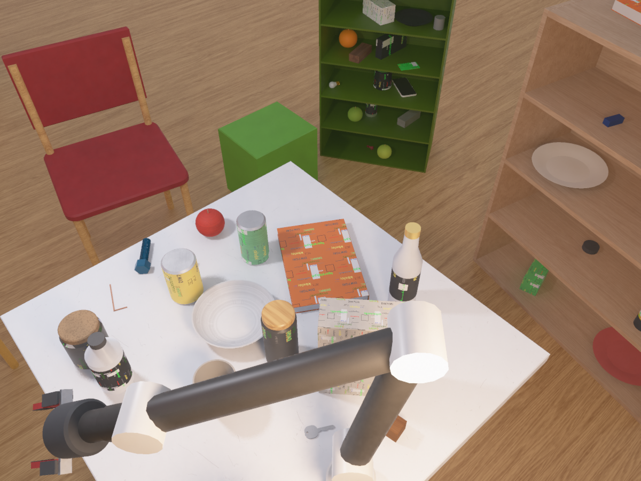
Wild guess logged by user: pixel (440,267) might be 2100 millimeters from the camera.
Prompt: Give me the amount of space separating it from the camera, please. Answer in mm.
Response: 2316 millimeters.

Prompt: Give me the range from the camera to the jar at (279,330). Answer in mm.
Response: 1024 millimeters.

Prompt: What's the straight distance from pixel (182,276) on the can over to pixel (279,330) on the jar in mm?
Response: 272 millimeters.

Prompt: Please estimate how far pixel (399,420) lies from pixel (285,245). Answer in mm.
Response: 501 millimeters.

